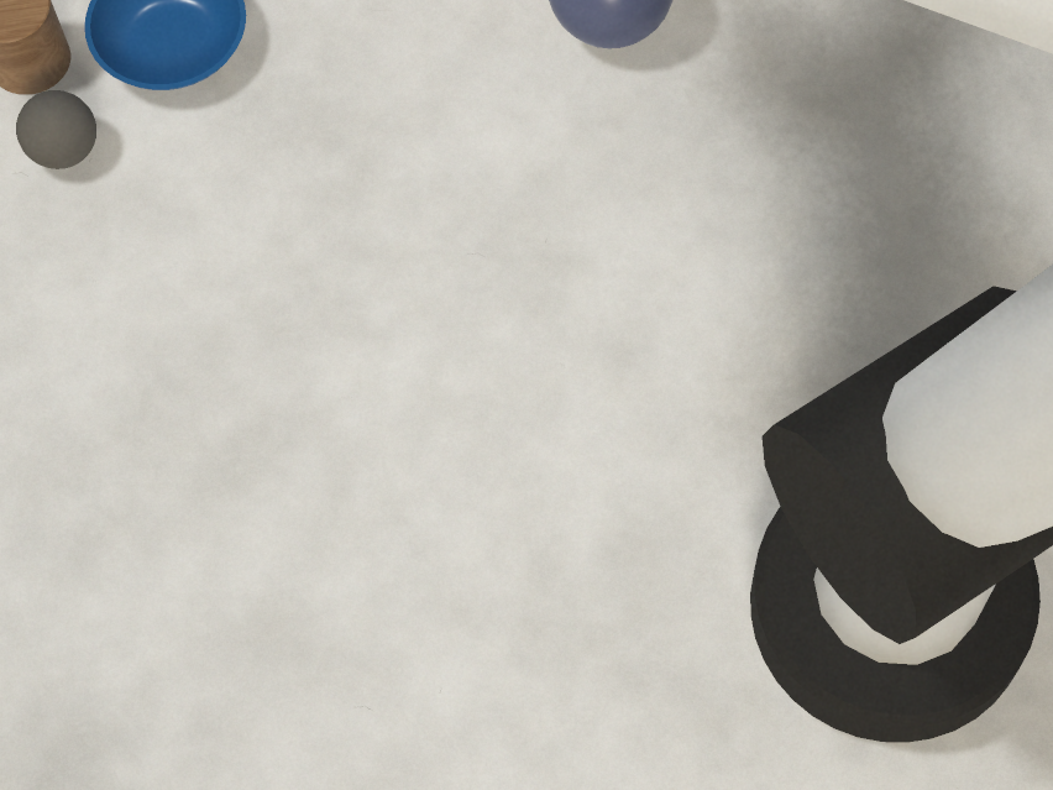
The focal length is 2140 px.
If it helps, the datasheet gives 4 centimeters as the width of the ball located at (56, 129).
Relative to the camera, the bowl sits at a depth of 117 centimeters.
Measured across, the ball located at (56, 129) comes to 4 centimeters.
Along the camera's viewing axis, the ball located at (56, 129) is 111 centimeters out.
